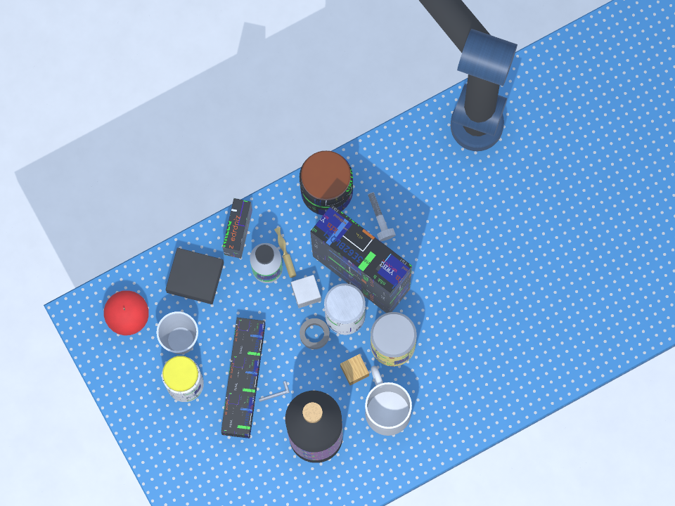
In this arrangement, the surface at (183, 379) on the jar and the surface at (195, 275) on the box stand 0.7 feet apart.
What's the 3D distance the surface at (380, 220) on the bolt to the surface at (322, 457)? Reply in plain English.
It comes to 1.4 feet.
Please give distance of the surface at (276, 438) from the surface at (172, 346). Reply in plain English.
I get 0.8 feet.
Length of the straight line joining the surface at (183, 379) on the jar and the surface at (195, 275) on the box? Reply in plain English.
0.7 feet
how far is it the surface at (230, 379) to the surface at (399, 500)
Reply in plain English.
I get 2.7 feet.
